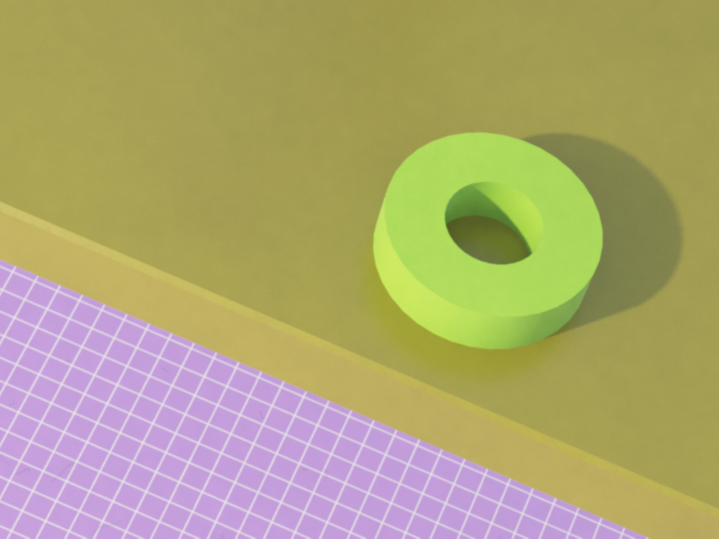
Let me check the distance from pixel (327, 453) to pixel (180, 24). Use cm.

96.2 cm

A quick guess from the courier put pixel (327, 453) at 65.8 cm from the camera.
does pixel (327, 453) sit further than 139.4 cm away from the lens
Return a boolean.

true

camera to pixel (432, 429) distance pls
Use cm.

96.6 cm

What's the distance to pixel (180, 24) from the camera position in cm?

101.4 cm

